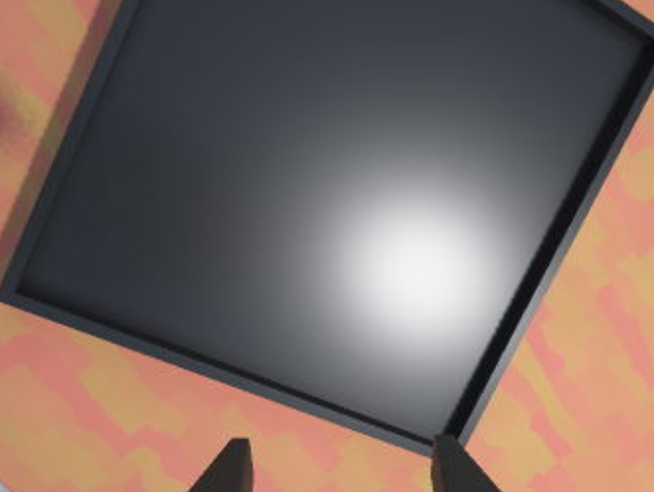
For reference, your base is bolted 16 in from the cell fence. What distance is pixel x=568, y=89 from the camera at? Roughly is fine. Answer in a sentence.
It's 14 in away.
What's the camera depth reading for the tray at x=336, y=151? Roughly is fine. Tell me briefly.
Roughly 13 in.
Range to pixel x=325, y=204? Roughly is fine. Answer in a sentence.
I'd say 13 in.
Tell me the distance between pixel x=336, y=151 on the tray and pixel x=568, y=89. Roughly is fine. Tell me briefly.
Roughly 5 in.
